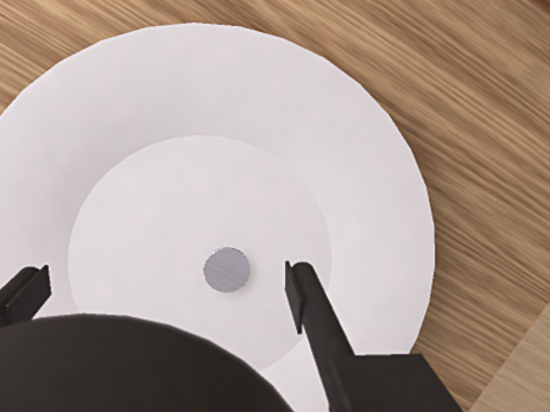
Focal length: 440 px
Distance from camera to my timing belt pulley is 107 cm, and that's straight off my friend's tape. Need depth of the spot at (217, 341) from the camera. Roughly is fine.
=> approx. 24 cm
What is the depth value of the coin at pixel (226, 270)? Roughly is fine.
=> approx. 23 cm
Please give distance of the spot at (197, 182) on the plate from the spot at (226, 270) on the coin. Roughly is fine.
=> approx. 5 cm
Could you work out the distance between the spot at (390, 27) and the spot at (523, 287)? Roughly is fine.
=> approx. 17 cm
